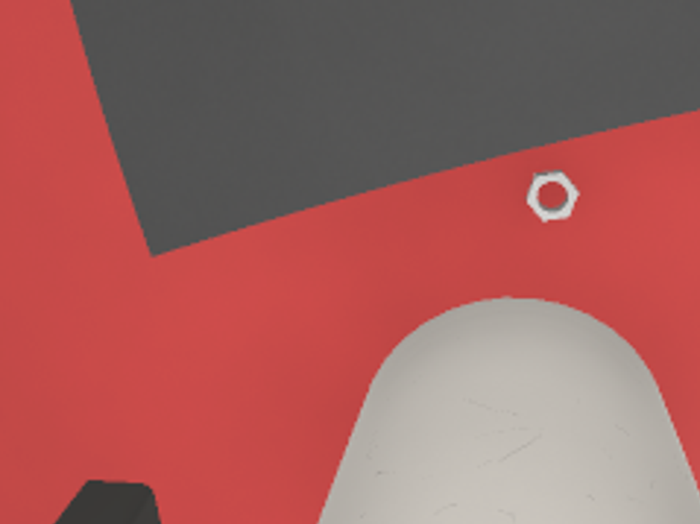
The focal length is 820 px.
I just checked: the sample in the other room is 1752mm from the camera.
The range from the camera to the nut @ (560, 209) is 167mm.
